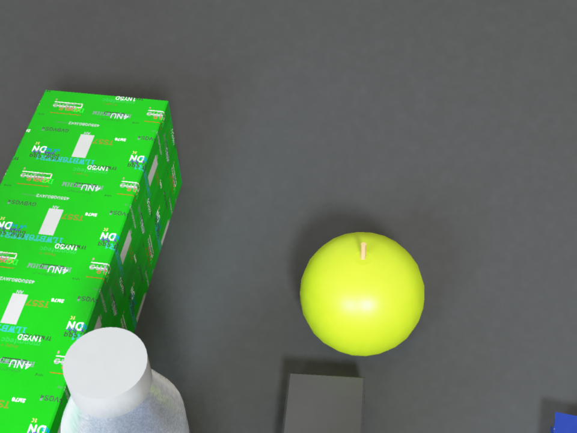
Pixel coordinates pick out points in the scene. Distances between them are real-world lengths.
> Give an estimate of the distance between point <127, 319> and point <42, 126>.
Roughly 0.113 m
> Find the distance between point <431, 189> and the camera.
Roughly 0.589 m
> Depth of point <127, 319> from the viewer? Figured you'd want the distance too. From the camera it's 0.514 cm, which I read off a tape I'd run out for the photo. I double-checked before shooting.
About 0.514 m, going by the photo. Is 0.514 cm a typo?
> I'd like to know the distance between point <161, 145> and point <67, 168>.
Roughly 0.055 m
